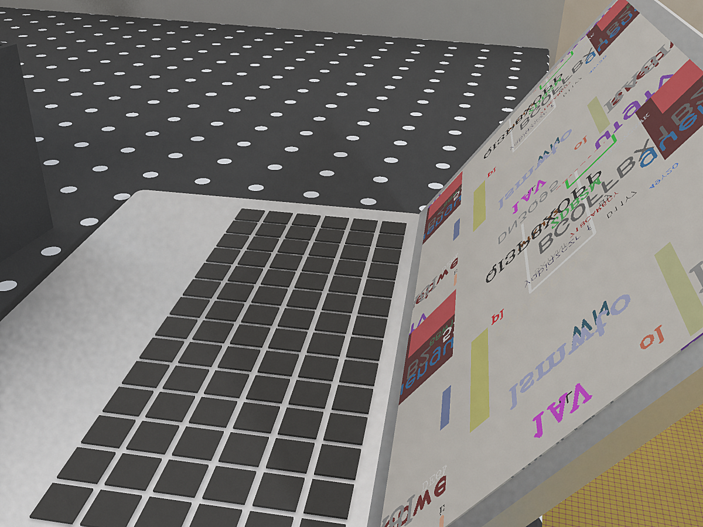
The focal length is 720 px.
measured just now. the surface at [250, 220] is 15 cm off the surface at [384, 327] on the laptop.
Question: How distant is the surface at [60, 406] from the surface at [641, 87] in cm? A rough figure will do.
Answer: I get 28 cm.

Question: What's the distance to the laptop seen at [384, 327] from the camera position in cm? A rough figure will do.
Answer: Depth: 37 cm.

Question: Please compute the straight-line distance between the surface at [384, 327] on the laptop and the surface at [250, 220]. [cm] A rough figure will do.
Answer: 15 cm, going by the figure you gave.

